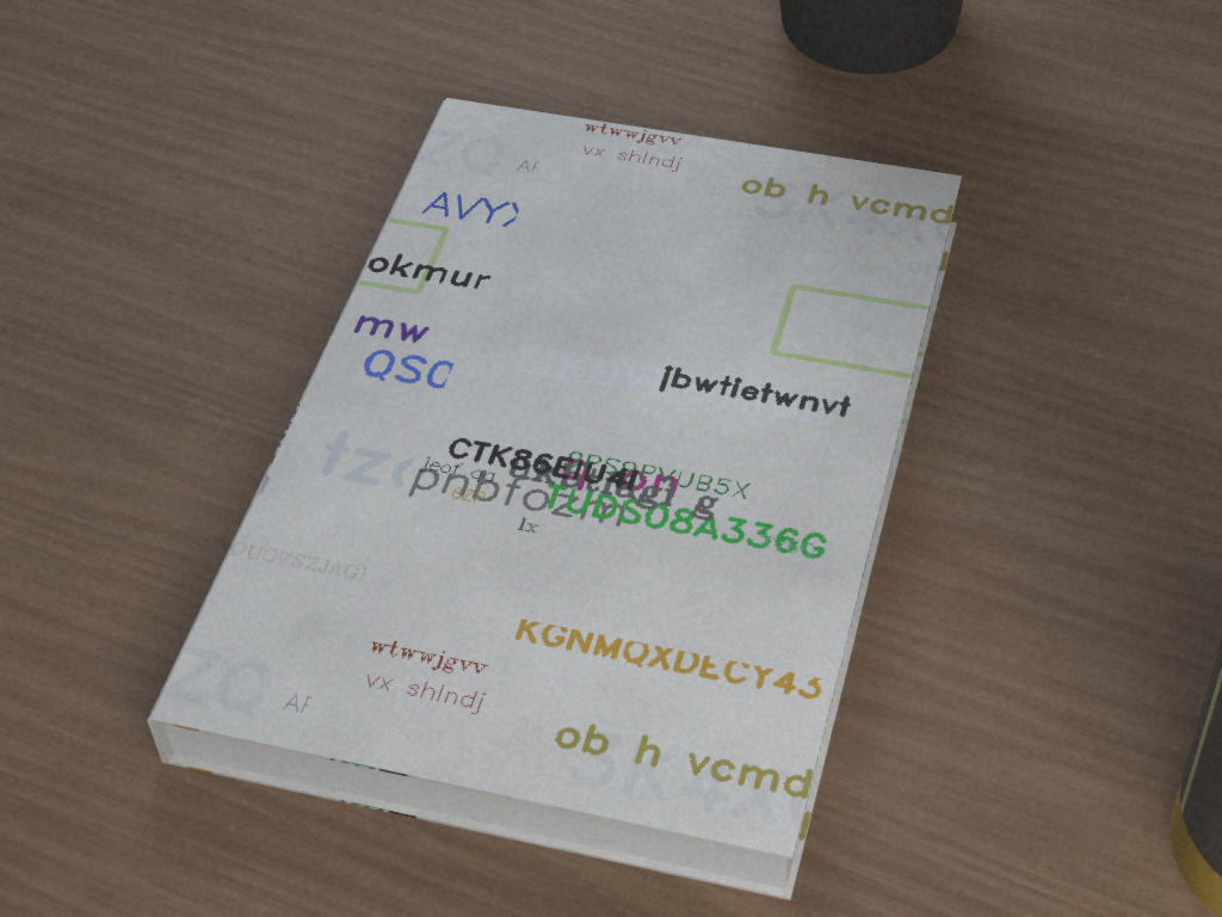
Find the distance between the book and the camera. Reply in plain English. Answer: That's 55 cm.
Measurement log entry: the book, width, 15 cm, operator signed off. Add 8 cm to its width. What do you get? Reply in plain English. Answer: That would be 23 cm.
